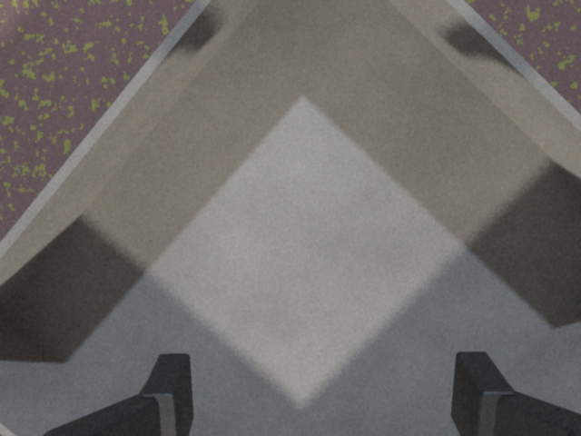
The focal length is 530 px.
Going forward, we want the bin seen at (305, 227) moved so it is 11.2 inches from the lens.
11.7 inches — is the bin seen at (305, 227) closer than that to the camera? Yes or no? Yes
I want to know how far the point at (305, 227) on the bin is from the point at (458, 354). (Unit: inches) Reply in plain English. The Euclidean distance from the point at (305, 227) on the bin to the point at (458, 354) measures 4.1 inches.
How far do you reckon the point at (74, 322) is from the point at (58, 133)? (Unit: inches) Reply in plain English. As the crow flies, the point at (74, 322) to the point at (58, 133) is 3.7 inches.
